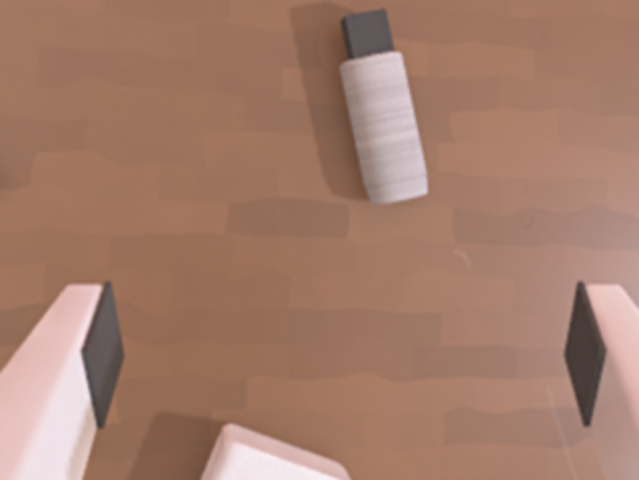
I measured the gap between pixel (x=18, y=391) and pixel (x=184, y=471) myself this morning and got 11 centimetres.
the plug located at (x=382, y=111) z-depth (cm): 19.6
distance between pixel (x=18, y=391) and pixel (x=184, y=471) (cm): 11
